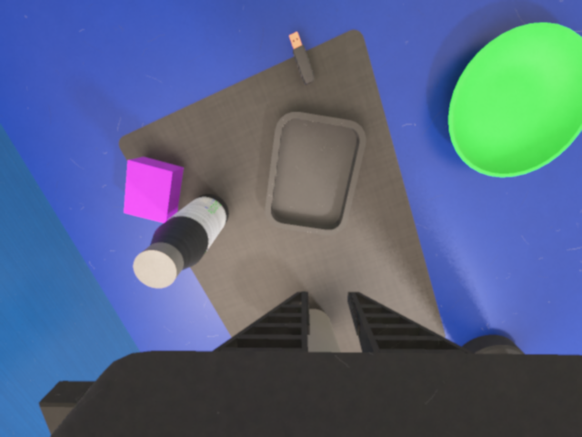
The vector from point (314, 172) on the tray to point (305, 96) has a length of 7.6 centimetres.
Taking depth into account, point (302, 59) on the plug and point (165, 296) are 32 centimetres apart.
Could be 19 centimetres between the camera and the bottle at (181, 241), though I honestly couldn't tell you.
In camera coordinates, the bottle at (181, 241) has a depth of 20.7 centimetres.
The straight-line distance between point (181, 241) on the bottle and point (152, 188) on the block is 10.1 centimetres.
